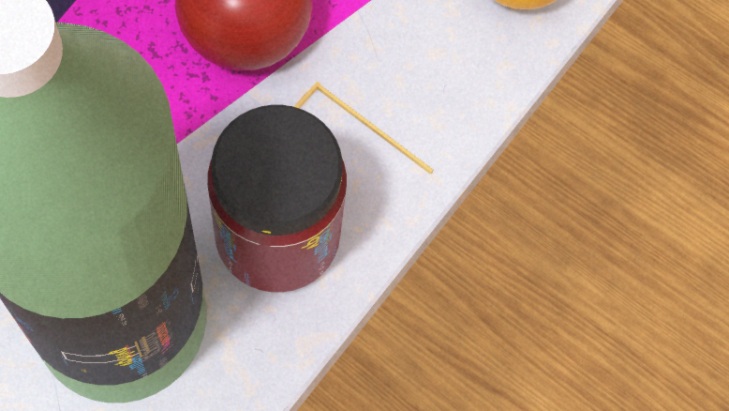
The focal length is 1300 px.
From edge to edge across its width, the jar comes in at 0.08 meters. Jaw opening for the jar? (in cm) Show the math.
Actual size ≈ 8.0 cm (your figure)
Answer: 8.0 cm
